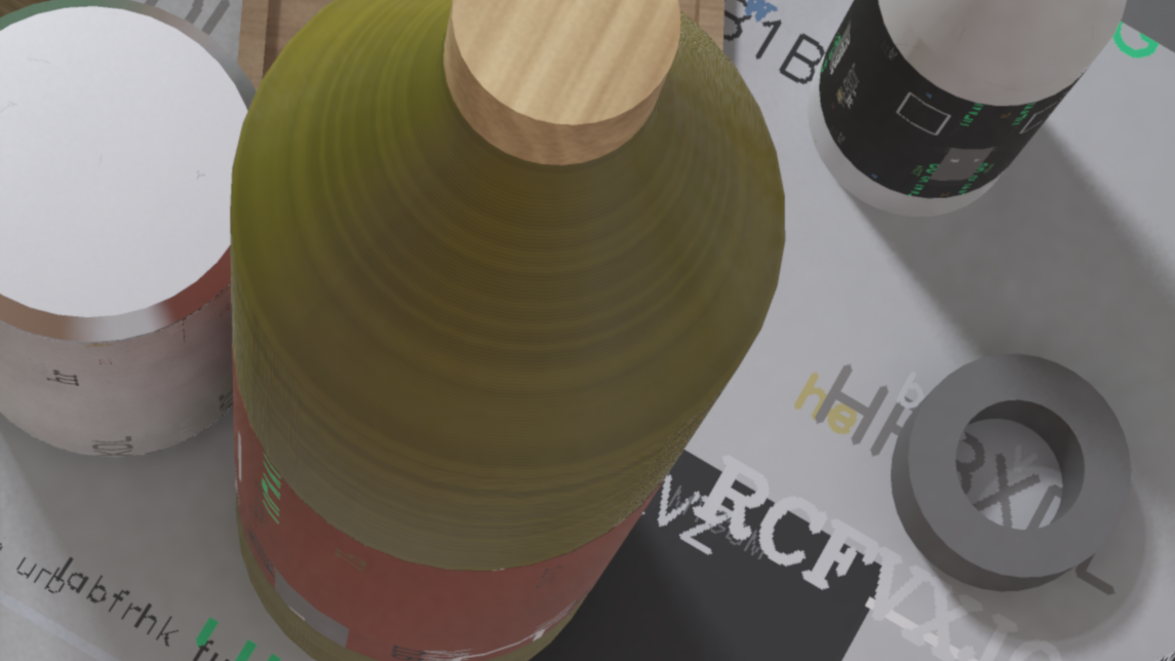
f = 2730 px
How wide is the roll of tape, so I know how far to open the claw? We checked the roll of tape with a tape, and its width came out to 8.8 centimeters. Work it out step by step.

Physical span ~ 8.8 cm (as stated)
Answer: 8.8 cm
